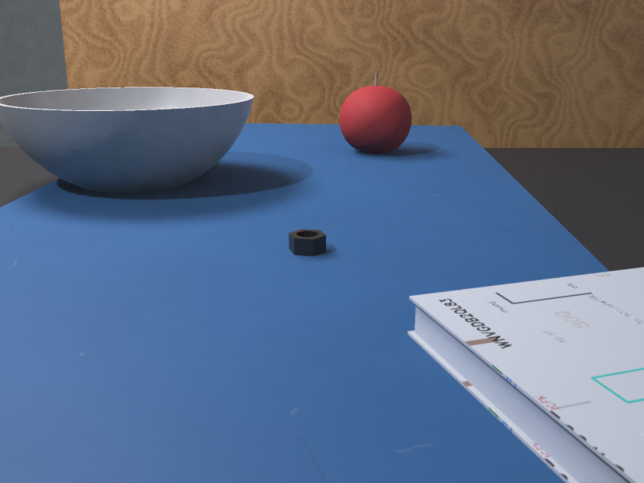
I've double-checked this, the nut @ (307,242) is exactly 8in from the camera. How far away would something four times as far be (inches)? 32
